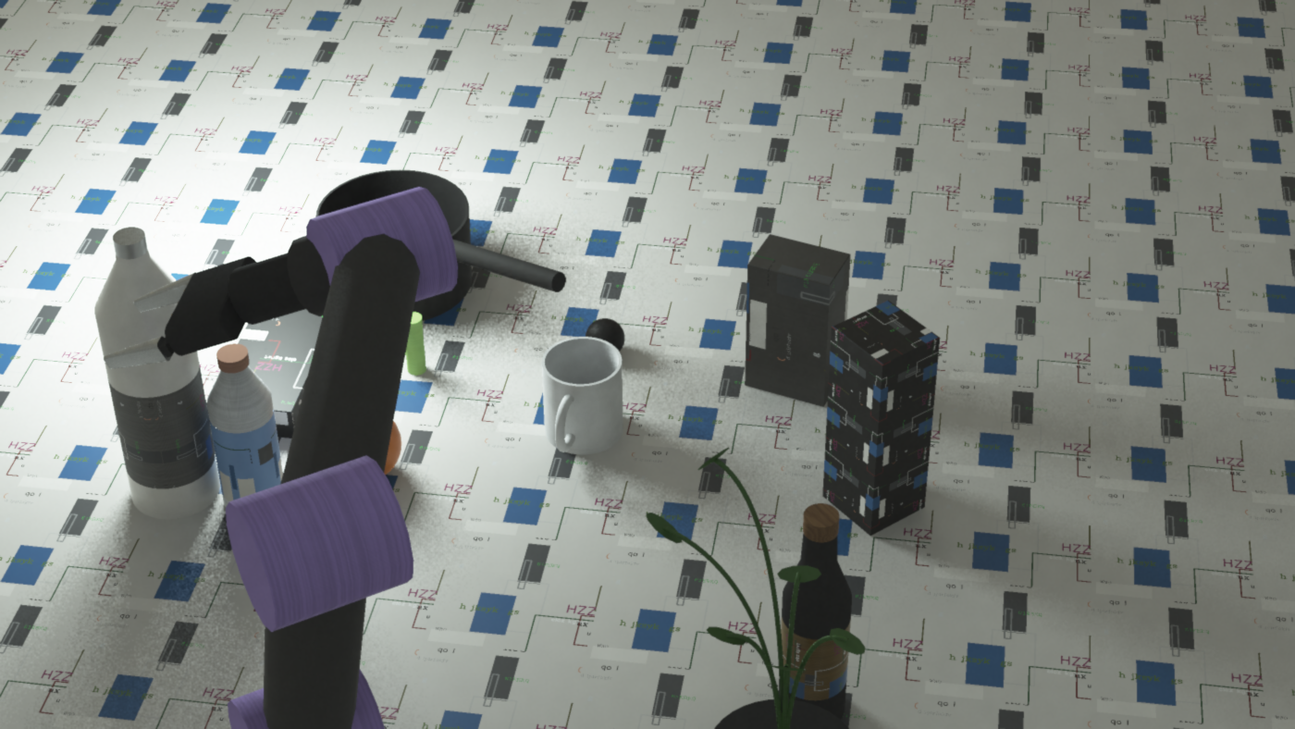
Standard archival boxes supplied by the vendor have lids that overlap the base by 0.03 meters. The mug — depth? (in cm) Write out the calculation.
Physical size: about 12.2 cm
Edges: (581, 337), (583, 454)
Size in pixels = sqrt((583 - 581)^2 + (454 - 337)^2) = 117 px
Focal length: about 2220 px
Distance = focal length * physical size / size in pixels = 2220 * 12.2 / 117 = 231.5 cm
